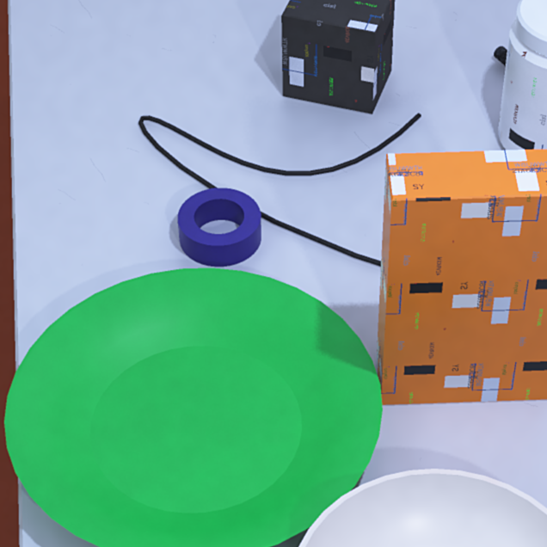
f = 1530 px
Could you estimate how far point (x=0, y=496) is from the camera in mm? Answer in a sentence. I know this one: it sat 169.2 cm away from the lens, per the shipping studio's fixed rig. The range from the camera to point (x=0, y=496) is 1692 mm.
